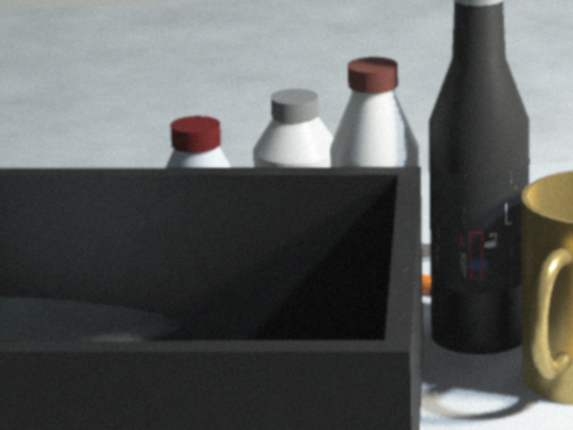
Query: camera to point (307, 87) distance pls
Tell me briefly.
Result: The camera is separated from point (307, 87) by 208 centimetres.
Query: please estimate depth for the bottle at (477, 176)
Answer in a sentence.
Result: Along the camera's viewing axis, the bottle at (477, 176) is 157 centimetres out.
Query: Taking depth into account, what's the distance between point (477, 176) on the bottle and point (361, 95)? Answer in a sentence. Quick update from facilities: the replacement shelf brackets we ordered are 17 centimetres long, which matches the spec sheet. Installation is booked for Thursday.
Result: As the crow flies, point (477, 176) on the bottle to point (361, 95) is 8 centimetres.
